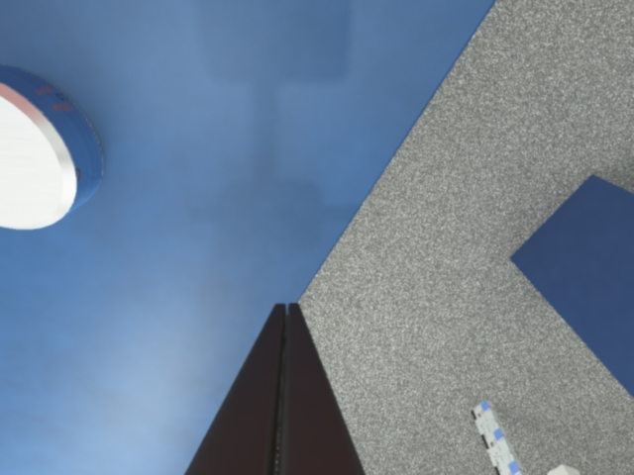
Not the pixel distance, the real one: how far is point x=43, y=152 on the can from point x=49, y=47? ~2.3 inches.
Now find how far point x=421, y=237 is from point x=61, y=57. ~44.2 inches.
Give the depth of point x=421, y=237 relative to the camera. ~46.4 inches.
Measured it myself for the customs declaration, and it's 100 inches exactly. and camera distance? 100 inches.
